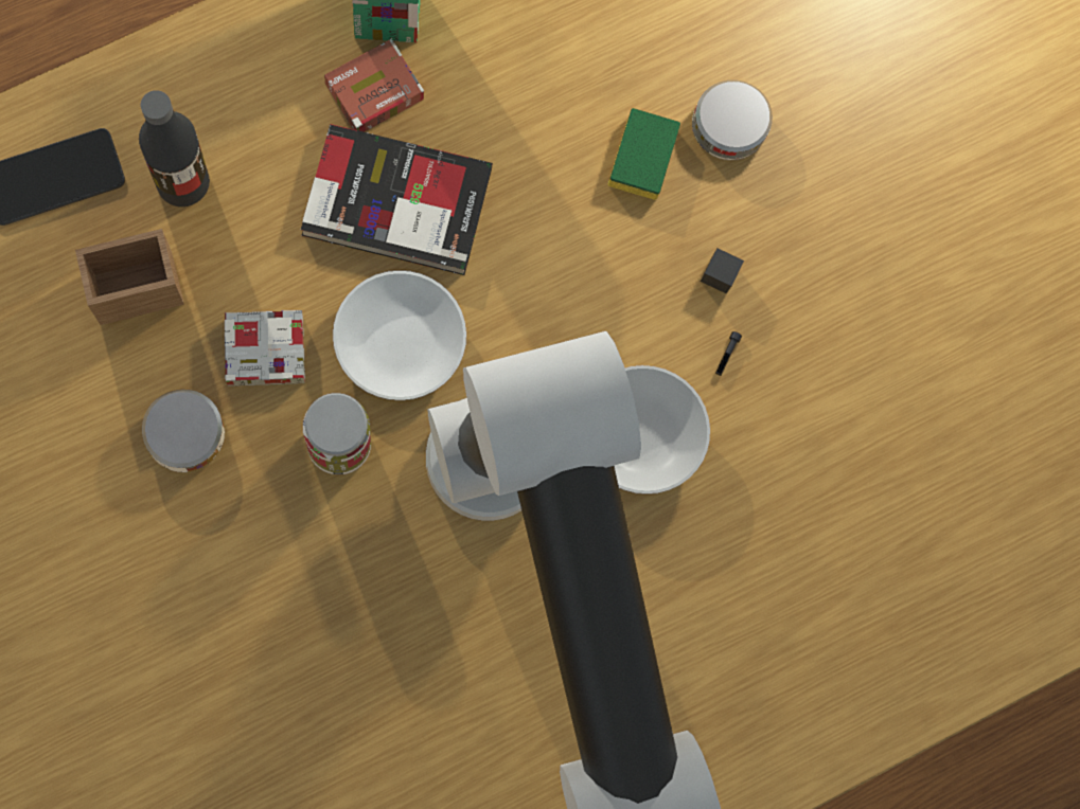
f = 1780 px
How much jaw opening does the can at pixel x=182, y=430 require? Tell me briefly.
For the can at pixel x=182, y=430, the width is 0.08 meters.
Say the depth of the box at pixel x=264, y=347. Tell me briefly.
The box at pixel x=264, y=347 has a depth from the camera of 1.91 meters.
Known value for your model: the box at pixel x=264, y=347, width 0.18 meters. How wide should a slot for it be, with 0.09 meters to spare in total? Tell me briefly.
Going by the figure you gave, it's 0.27 meters.
